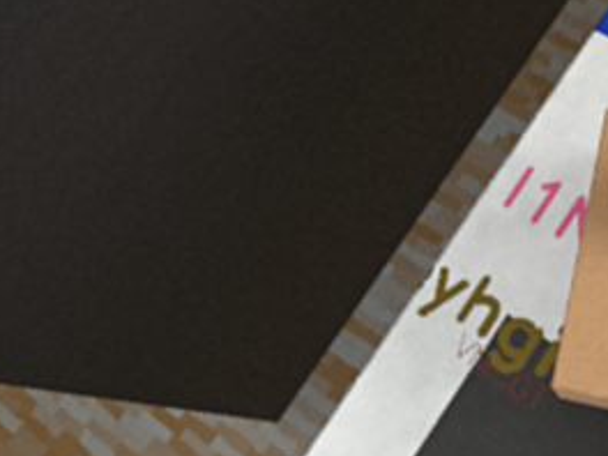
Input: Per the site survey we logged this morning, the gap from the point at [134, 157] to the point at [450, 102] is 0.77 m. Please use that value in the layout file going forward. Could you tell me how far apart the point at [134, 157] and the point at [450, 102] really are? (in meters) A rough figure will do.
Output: 0.77 m.
